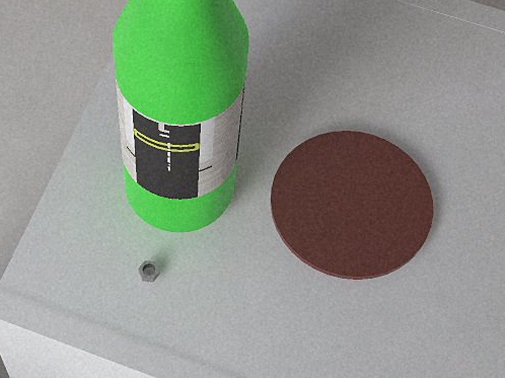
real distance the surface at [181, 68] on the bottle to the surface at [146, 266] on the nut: 15 centimeters
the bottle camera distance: 47 centimeters
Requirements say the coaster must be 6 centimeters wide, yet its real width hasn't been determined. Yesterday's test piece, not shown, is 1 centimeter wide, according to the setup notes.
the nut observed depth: 59 centimeters
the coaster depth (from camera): 60 centimeters
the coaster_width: 9 centimeters
